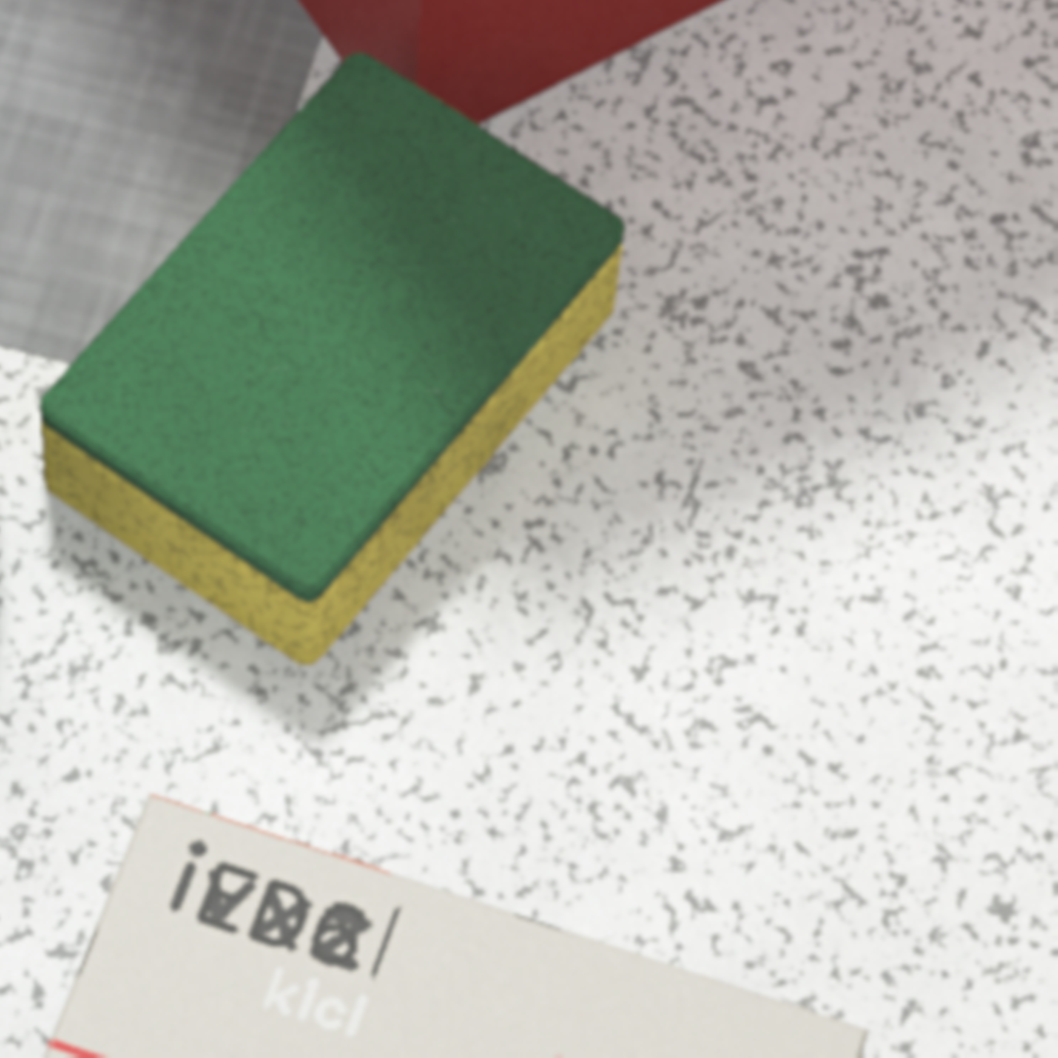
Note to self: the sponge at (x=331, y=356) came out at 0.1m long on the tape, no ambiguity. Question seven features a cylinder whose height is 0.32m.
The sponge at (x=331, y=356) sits 0.93m from the camera.
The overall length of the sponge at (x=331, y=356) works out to 0.1m.
